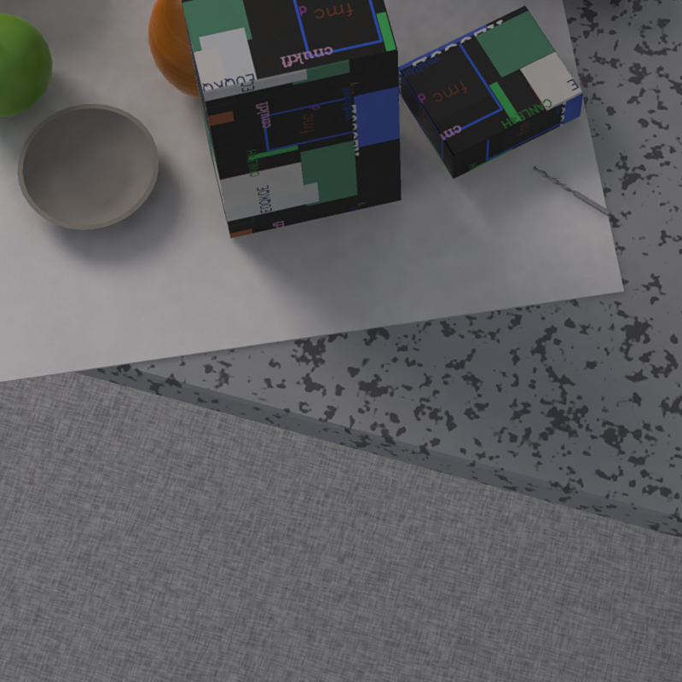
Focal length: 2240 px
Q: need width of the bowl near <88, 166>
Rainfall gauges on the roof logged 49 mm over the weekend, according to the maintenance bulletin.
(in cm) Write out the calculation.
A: Depth ≈ 129.6 cm
Opposite edges: (18, 167), (158, 167)
Span in pixels = 158 − 18 = 140 px
Actual span = depth × span in pixels ÷ focal length = 129.6 × 140 ÷ 2240 = 8.1 cm
